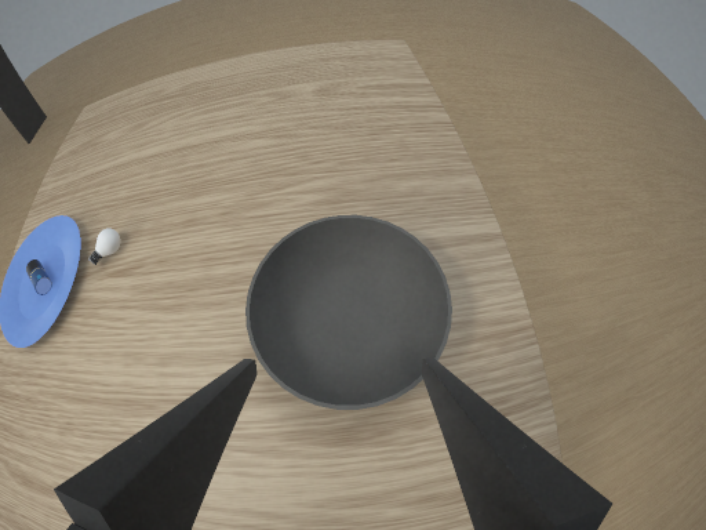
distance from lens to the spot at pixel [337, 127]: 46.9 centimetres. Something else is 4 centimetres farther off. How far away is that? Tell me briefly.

That would be 50.9 centimetres.

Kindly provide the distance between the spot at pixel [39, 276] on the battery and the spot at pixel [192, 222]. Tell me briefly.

Straight line: 27.3 centimetres.

